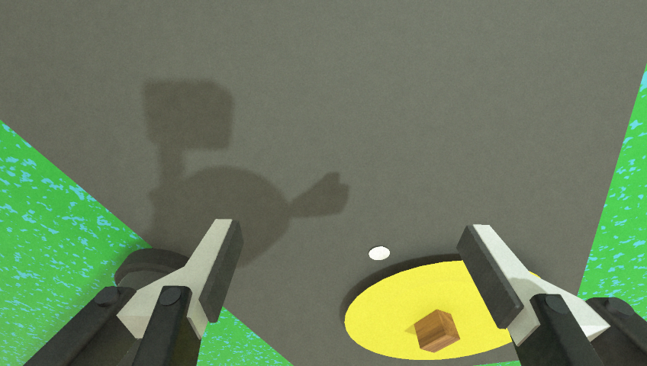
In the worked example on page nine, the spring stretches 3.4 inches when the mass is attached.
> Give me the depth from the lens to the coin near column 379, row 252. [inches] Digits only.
10.1
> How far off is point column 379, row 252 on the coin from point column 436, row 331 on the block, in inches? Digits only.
5.3
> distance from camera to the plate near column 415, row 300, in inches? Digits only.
11.9
